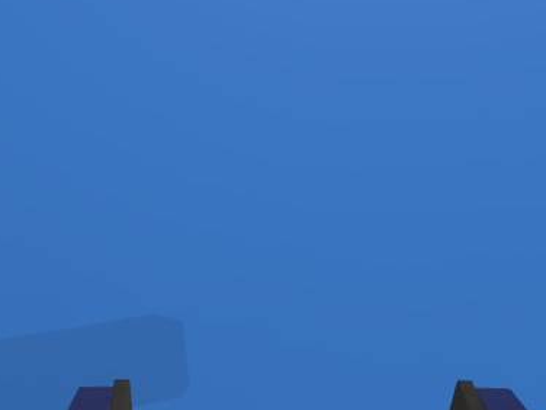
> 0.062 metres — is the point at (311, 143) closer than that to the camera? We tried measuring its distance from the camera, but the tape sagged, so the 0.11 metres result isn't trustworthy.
no
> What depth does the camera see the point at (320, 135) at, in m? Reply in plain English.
Somewhere near 0.096 metres.
